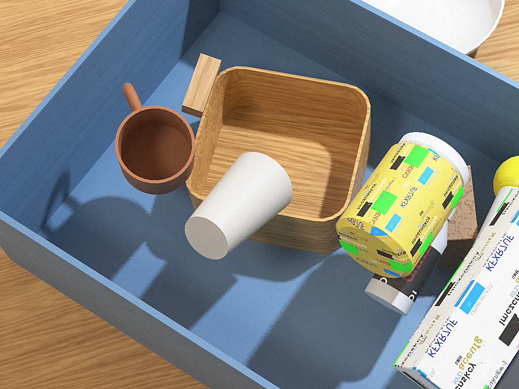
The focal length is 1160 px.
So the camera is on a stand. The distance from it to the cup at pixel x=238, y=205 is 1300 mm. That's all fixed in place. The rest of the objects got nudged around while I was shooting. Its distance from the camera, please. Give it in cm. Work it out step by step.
Depth ≈ 130.0 cm (given)
No estimate is needed, so the answer is 130.0 cm.
